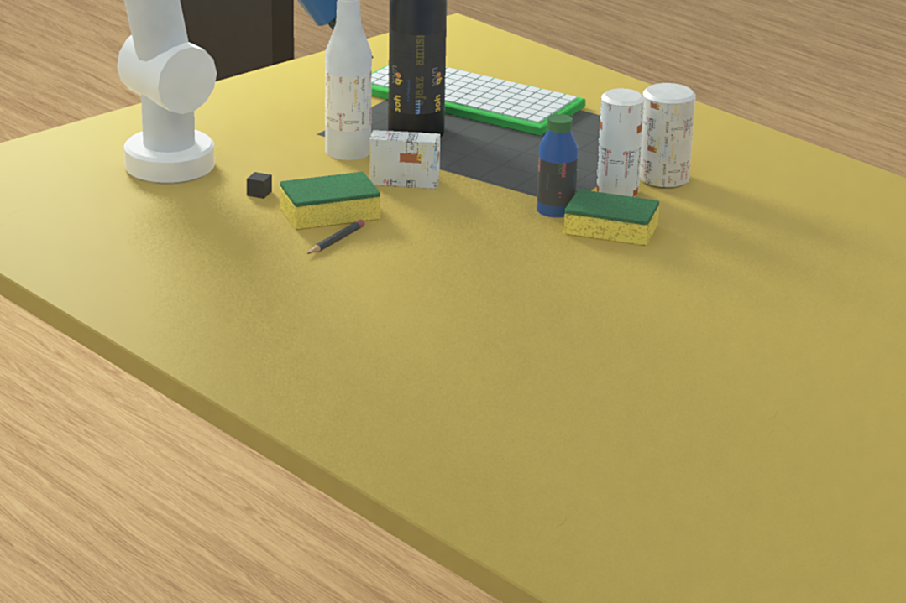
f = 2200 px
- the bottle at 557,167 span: 0.13 metres
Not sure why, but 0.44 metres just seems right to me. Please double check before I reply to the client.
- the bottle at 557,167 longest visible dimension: 0.13 metres
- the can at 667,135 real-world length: 0.13 metres
